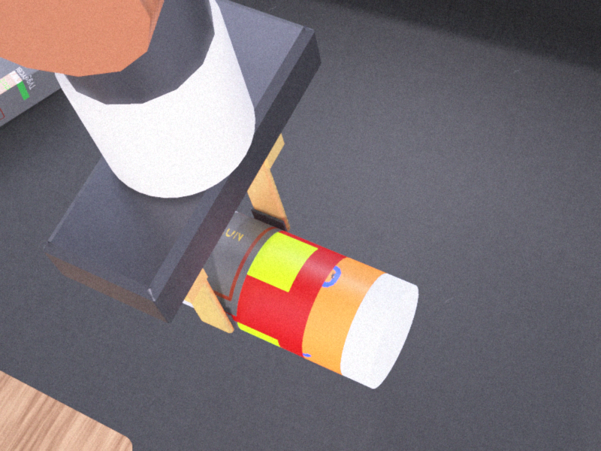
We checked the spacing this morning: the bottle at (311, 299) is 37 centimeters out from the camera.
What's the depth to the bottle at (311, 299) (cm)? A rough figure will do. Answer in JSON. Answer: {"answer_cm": 37}
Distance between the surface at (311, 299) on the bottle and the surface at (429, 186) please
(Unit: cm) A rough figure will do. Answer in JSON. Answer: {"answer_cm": 26}
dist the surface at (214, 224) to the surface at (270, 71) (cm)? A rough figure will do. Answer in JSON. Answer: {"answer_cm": 5}
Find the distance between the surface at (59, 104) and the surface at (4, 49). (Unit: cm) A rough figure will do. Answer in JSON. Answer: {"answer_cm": 42}
